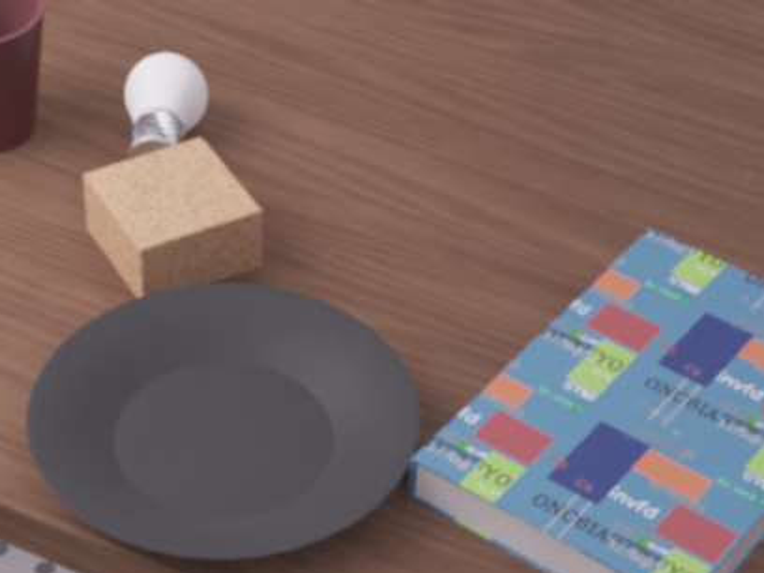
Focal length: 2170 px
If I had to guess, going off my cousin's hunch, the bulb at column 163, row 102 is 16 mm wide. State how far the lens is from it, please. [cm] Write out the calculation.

Physical span ≈ 4.0 cm
Opposite edges: (128, 107), (205, 102)
Span in the image = √((205 - 128)² + (107 - 102)²) = 77 px
Distance = focal length × physical span / span in the image = 2170 × 4.0 / 77 = 112.7 cm
